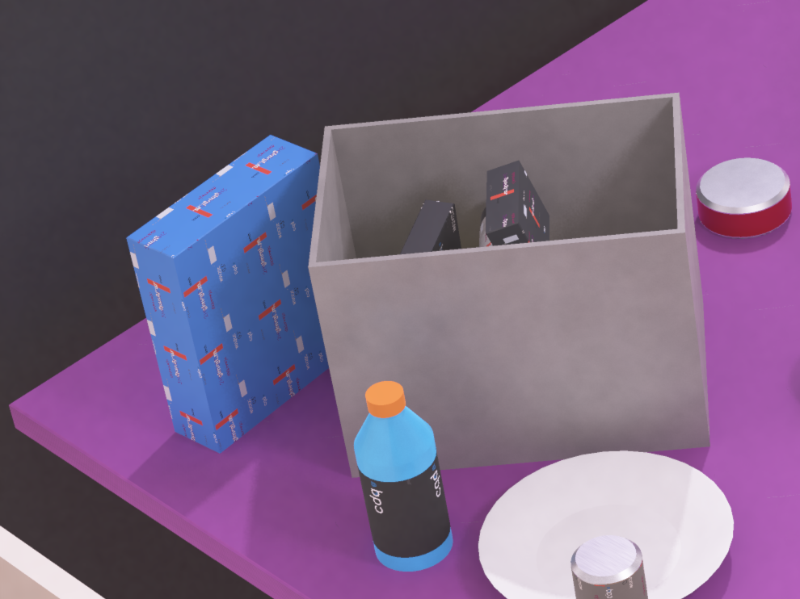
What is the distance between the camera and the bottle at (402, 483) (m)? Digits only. 2.48
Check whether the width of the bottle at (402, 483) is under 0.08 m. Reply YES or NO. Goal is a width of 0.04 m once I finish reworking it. YES
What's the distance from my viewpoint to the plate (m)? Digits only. 2.57
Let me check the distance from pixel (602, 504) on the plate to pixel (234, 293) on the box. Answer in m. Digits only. 0.36
